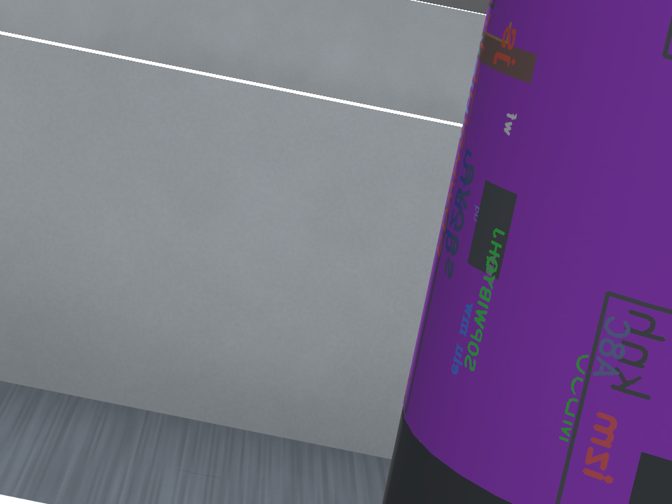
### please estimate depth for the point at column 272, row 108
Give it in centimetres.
34.3 centimetres

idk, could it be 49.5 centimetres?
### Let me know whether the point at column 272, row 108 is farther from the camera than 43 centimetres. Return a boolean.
false

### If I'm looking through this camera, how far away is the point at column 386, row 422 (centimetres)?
35.7 centimetres

